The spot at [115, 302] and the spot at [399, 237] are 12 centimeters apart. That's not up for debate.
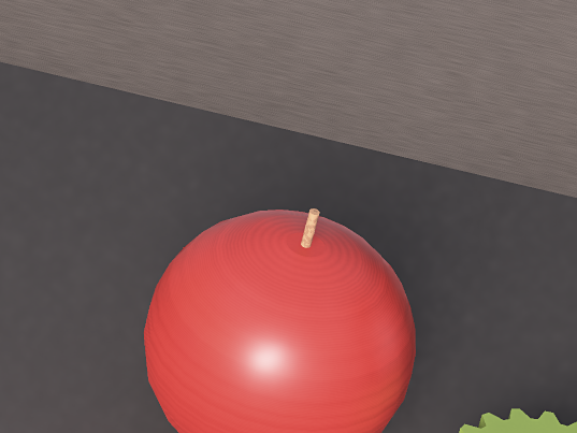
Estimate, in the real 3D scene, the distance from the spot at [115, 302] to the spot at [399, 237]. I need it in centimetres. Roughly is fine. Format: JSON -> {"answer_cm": 12}
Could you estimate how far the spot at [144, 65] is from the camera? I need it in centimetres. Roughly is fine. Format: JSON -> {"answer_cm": 261}
